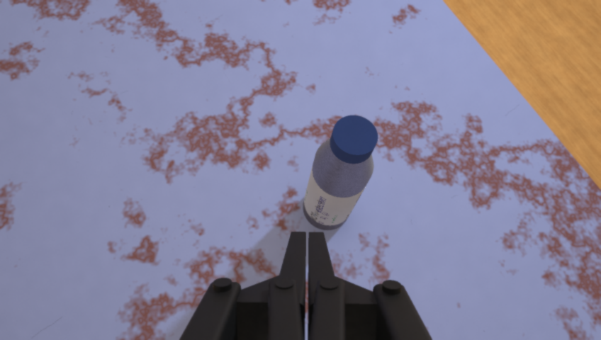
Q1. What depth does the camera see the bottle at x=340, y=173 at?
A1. ~30.1 centimetres

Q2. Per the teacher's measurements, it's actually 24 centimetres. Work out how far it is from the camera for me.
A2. 24 centimetres

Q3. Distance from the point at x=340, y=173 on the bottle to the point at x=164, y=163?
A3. ~15.5 centimetres

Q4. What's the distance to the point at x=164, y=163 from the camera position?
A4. ~33.1 centimetres

